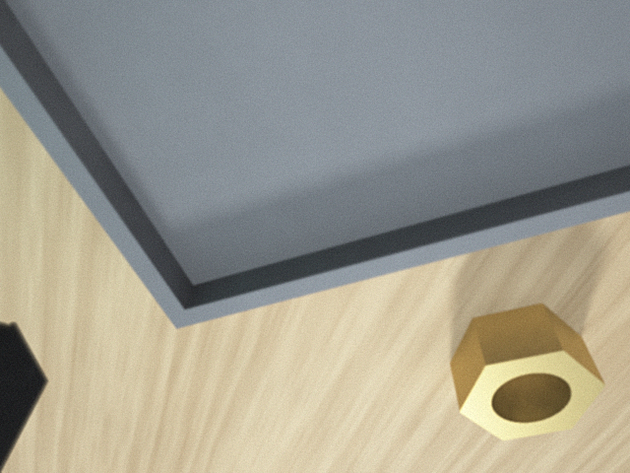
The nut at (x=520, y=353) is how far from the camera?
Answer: About 154mm from the camera.
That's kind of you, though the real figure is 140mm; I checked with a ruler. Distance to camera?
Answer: It's 140mm, as stated.
